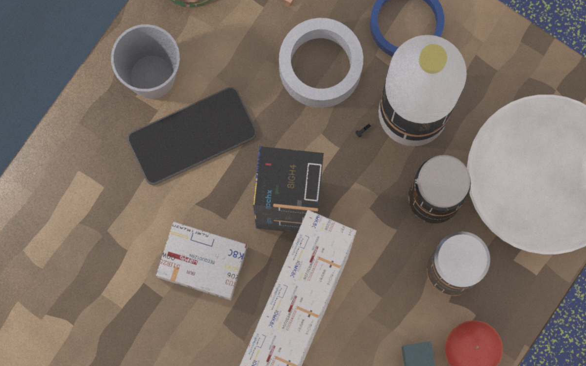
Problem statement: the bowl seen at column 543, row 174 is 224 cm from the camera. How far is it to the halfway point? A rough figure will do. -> 112 cm.
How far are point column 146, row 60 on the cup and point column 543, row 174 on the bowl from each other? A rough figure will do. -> 52 cm.
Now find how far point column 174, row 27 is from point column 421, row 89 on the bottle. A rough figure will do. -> 42 cm.
